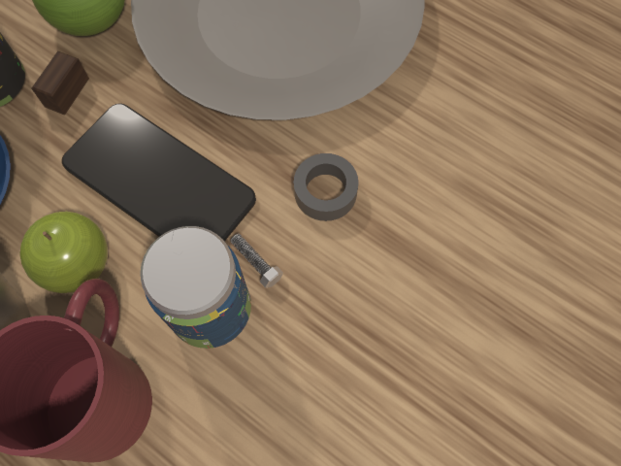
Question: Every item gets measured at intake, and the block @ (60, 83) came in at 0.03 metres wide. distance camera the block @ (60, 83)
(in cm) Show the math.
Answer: Physical span ≈ 3.0 cm (given)
Edges: (44, 71), (77, 93)
Span in pixels = √((77 − 44)² + (93 − 71)²) = 40 px
Focal length ≈ 620 px
Depth = focal length × physical span ÷ span in pixels = 620 × 3.0 ÷ 40 = 46.5 cm
